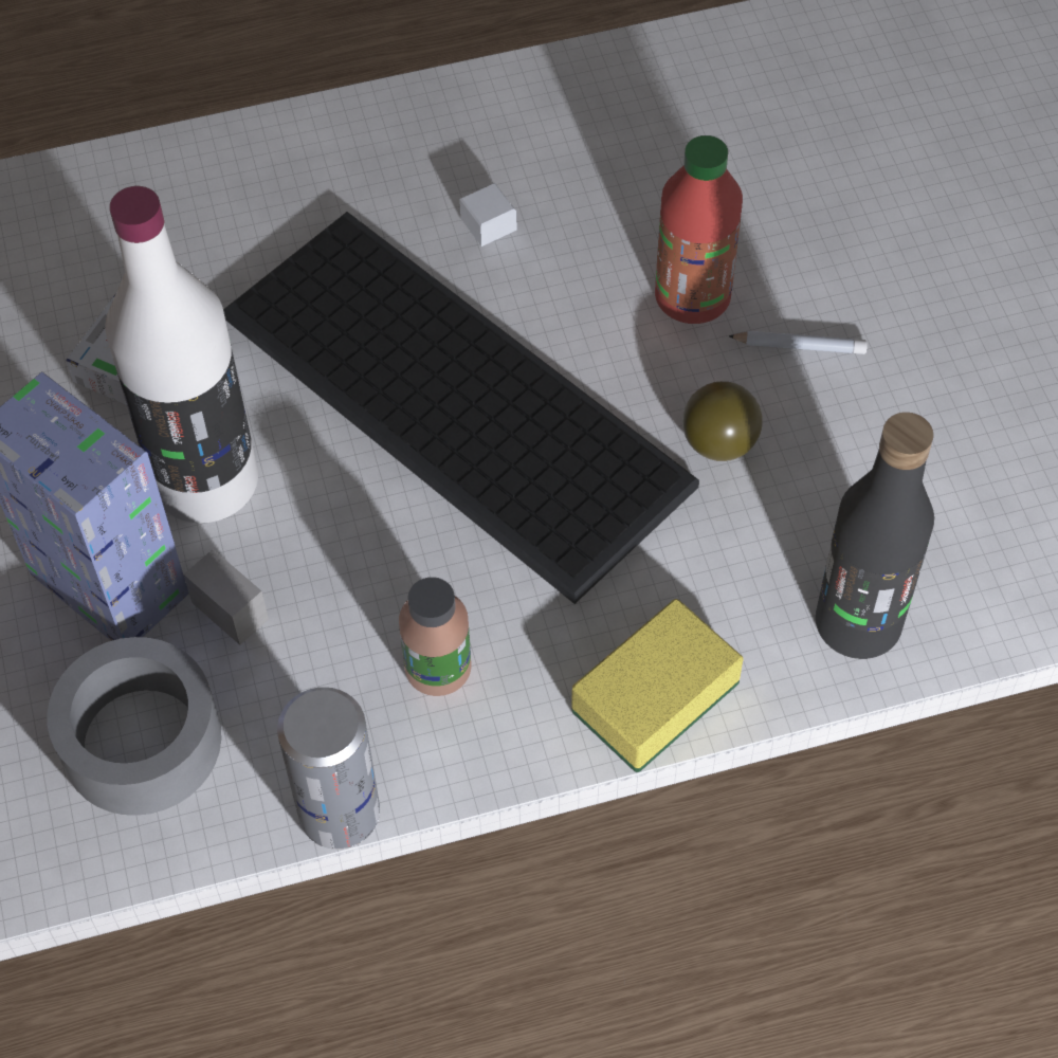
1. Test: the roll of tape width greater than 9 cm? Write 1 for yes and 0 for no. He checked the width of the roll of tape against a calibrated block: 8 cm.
0
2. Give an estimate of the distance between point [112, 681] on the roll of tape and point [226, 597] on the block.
7 cm
